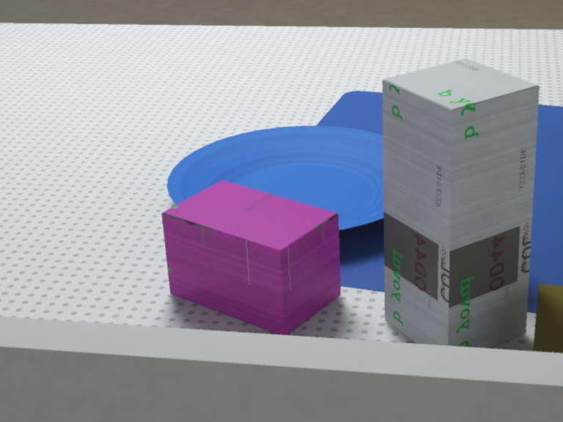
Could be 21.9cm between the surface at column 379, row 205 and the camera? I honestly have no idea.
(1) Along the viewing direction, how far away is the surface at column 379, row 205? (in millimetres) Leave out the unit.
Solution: 929
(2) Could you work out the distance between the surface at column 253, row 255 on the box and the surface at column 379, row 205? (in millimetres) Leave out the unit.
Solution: 213
